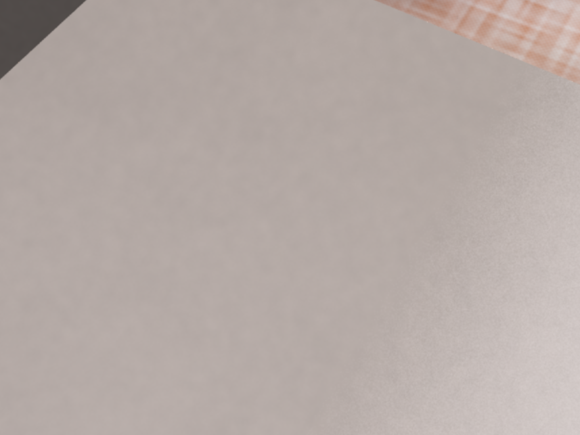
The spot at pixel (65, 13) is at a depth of 619 millimetres.
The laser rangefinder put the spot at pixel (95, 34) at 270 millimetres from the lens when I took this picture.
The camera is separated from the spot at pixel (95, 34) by 270 millimetres.
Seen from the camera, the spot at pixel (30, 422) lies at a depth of 200 millimetres.
